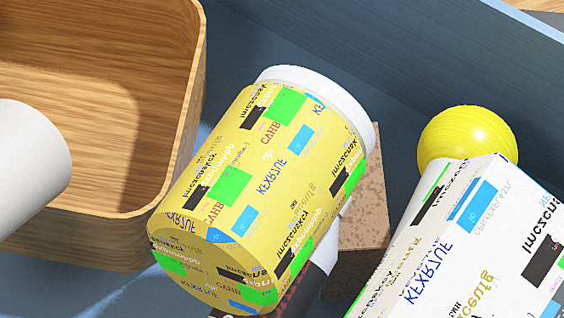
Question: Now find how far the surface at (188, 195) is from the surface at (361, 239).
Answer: Approx. 15.9 centimeters

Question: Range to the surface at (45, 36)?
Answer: Approx. 134.5 centimeters

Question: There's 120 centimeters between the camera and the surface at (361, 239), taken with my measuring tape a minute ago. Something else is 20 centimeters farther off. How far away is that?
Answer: 140 centimeters

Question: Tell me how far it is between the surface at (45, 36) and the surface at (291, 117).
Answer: Approx. 30 centimeters

